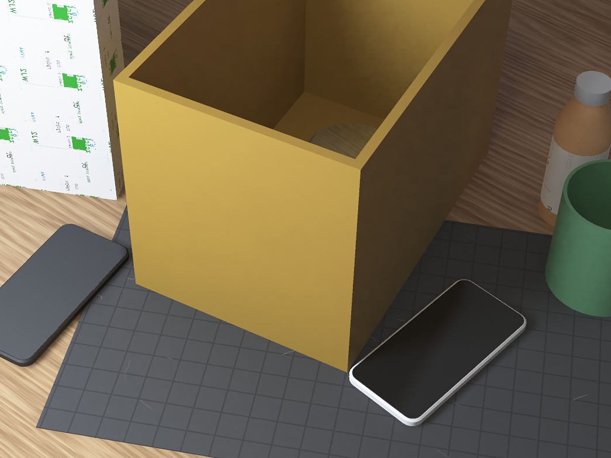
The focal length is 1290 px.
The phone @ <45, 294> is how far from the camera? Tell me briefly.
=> Approximately 107.4 cm.
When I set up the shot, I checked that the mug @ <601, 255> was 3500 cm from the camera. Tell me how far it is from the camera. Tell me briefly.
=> Roughly 103.1 cm. The 3500 cm figure must have the wrong number or unit.
